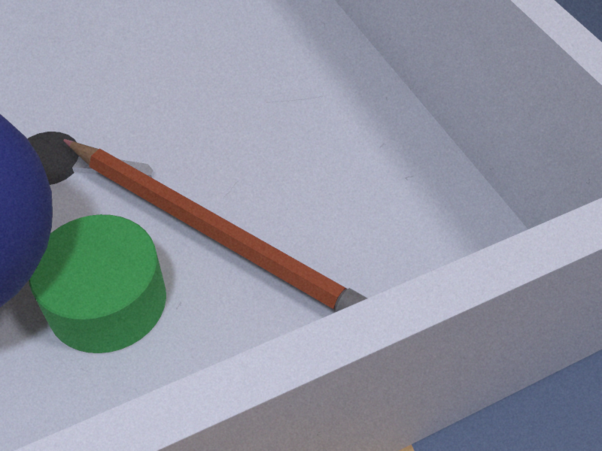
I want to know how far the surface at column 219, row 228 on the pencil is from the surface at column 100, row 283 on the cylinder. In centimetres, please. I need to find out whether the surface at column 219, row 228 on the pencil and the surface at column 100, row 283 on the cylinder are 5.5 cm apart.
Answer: 4.6 cm
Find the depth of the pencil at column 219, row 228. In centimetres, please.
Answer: 25.4 cm
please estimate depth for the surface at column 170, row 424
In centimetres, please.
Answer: 14.8 cm
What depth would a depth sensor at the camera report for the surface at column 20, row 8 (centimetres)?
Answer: 34.3 cm
